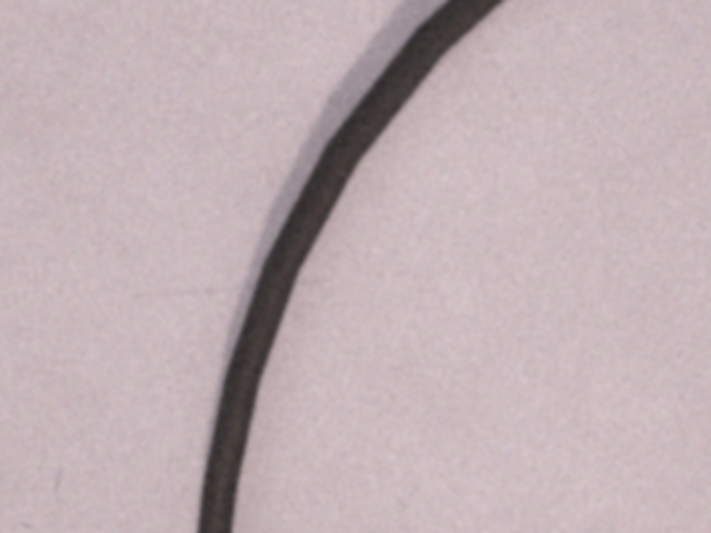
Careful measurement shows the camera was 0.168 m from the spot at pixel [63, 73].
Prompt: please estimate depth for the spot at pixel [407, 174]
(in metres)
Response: 0.164 m

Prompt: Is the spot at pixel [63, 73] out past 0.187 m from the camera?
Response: No

